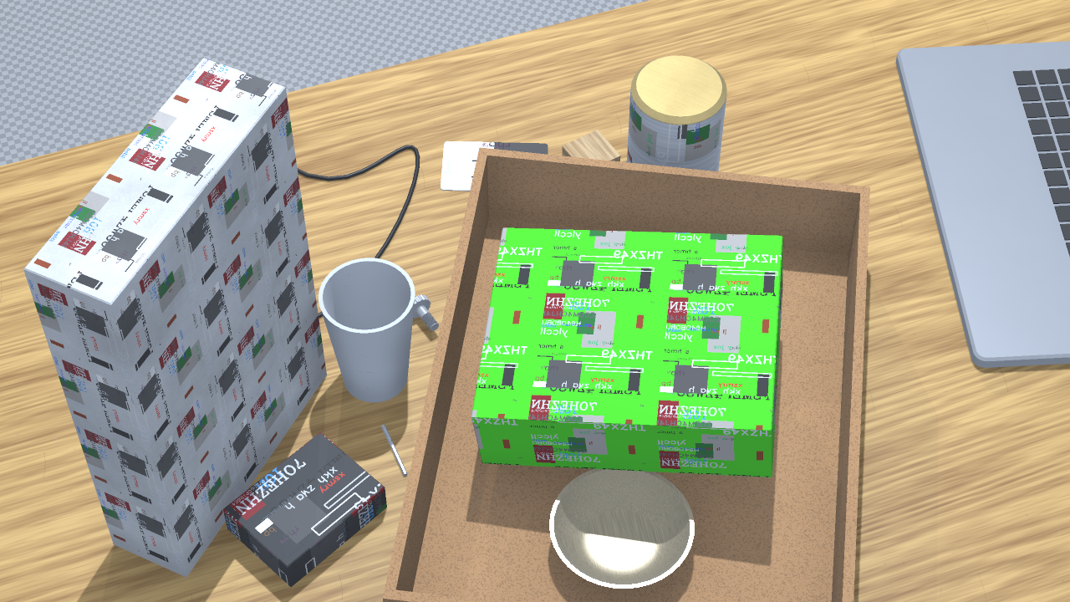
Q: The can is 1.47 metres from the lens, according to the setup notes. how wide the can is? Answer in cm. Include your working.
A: Depth = 147.0 cm (your figure)
Edges: (629, 106), (724, 116)
Size in the image = √((724 − 629)² + (116 − 106)²) = 96 px
Focal length ≈ 1920 px
Physical size = depth × size in the image / focal length = 147.0 × 96 / 1920 = 7.3 cm
